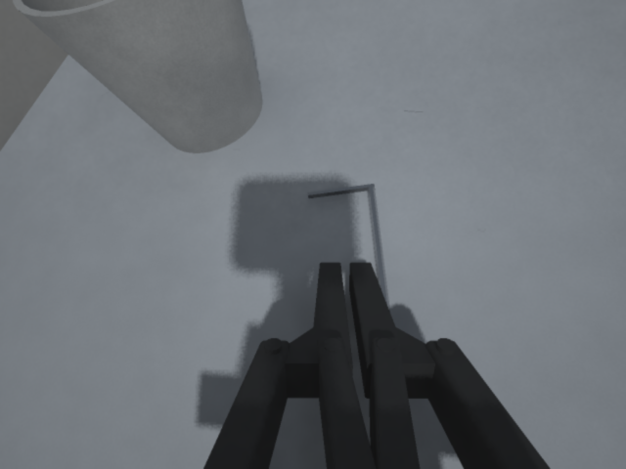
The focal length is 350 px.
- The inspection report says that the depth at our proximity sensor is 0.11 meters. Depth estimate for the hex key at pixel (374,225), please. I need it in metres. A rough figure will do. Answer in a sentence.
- The hex key at pixel (374,225) is at a depth of 0.15 meters.
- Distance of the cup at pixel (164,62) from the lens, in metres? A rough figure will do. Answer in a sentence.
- The scene depth at the cup at pixel (164,62) is 0.14 meters.
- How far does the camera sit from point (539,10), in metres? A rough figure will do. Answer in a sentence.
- The range from the camera to point (539,10) is 0.19 meters.
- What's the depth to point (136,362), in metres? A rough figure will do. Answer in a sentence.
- The distance from the camera to point (136,362) is 0.14 meters.
